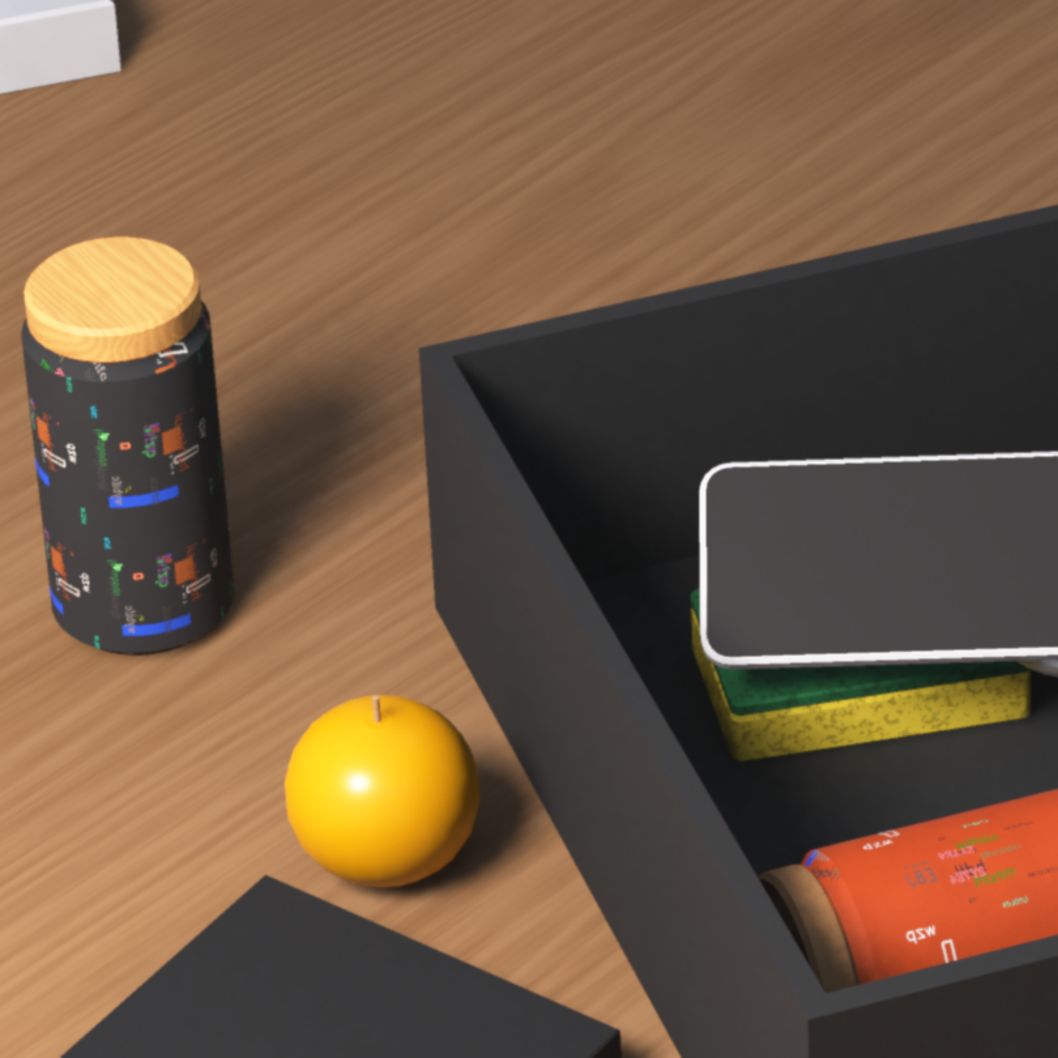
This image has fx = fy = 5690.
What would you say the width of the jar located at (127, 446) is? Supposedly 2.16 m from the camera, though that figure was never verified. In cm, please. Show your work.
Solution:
Depth ≈ 211.3 cm
Edge pixels: (36, 455), (220, 437)
Size in the image = sqrt((220 - 36)^2 + (455 - 437)^2) = 185 px
Actual size = depth * size in the image / focal length = 211.3 * 185 / 5690 = 6.9 cm
